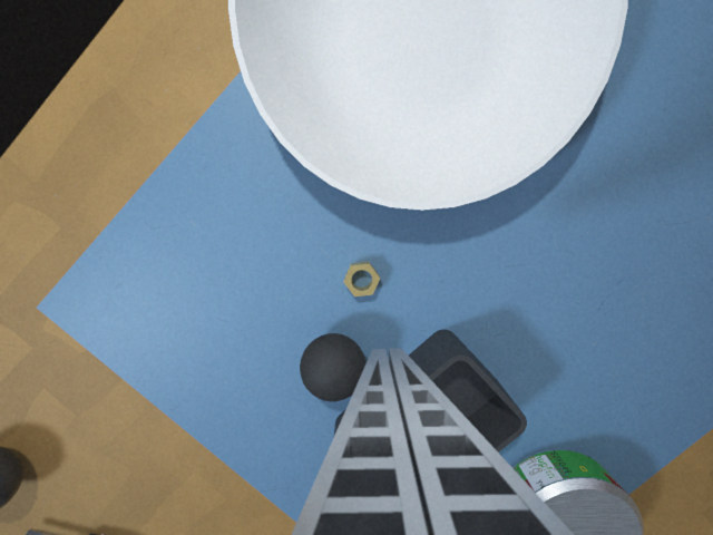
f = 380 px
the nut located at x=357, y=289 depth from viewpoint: 23.3 cm
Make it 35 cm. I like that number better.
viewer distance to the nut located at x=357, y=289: 23.3 cm
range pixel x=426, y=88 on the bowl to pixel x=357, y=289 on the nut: 12.2 cm
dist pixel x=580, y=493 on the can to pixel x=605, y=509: 2 cm
